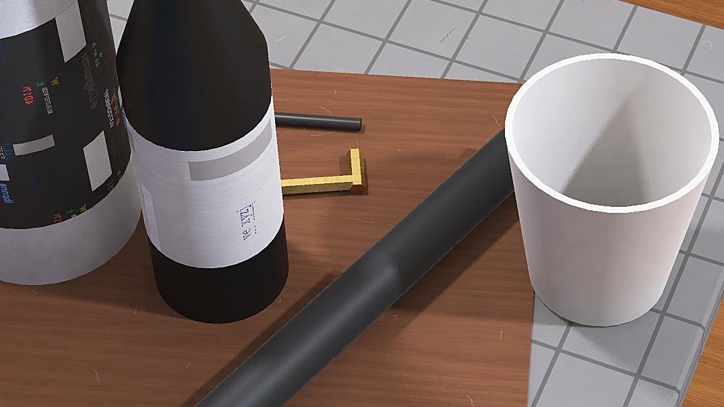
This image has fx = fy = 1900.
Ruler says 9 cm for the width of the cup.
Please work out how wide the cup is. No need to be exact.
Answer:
9 cm.
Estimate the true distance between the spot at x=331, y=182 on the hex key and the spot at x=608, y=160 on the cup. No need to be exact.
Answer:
14 cm.
